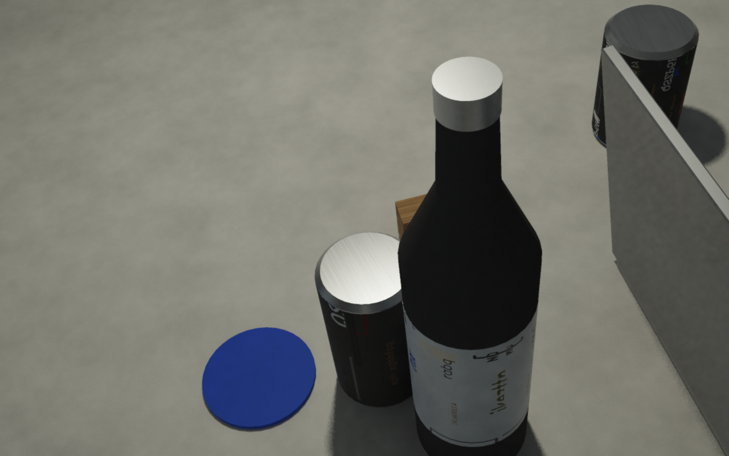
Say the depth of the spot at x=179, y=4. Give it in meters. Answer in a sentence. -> The depth of the spot at x=179, y=4 is 0.973m.
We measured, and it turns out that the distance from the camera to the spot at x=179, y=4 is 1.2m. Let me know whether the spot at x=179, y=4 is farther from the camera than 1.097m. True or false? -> True
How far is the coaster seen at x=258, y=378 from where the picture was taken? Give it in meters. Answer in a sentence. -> In camera coordinates, the coaster seen at x=258, y=378 has a depth of 0.756m.
